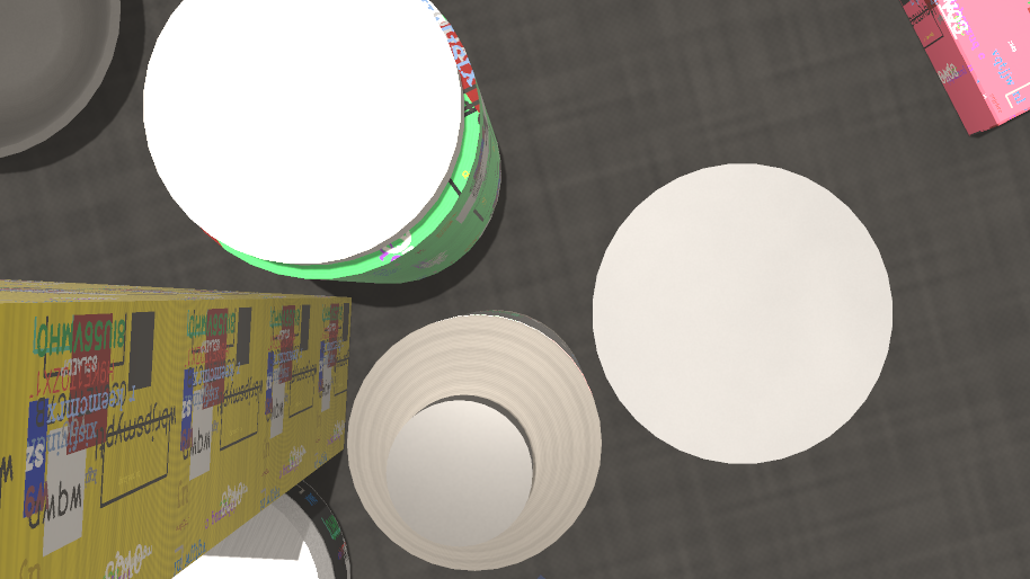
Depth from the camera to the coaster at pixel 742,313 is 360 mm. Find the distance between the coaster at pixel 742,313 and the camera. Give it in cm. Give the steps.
Depth ≈ 36.0 cm (as stated)
So the depth is 36.0 cm.
